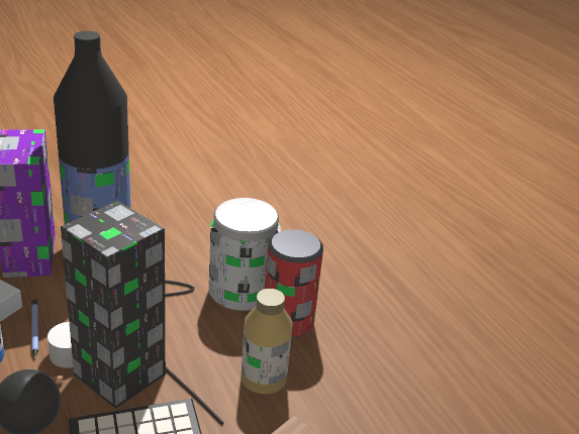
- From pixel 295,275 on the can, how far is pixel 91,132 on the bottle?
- 29.9 centimeters.
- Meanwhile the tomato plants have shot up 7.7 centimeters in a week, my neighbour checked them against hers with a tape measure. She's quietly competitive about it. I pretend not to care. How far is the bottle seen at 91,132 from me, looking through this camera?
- 93.7 centimeters.
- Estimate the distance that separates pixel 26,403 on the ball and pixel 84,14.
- 132.5 centimeters.
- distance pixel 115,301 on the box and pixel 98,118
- 26.2 centimeters.
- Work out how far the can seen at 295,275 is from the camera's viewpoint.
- 90.7 centimeters.
